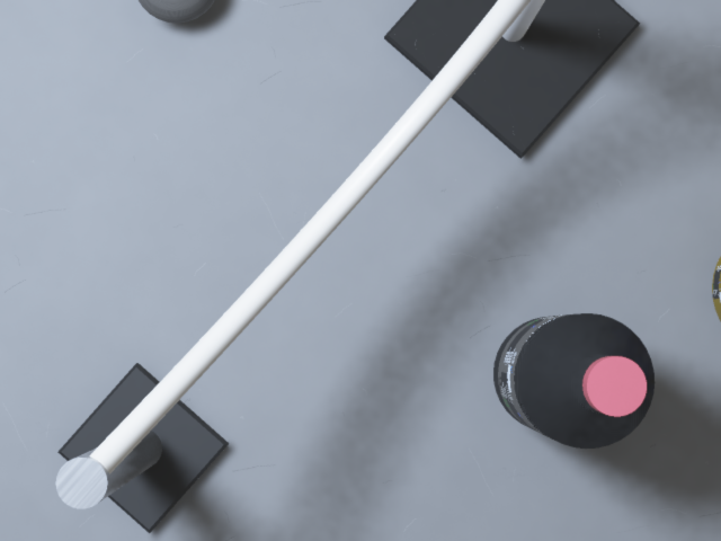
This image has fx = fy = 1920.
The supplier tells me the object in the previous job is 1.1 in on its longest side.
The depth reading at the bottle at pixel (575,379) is 39.6 in.
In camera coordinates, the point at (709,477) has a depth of 49.5 in.
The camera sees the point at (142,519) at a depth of 48.8 in.
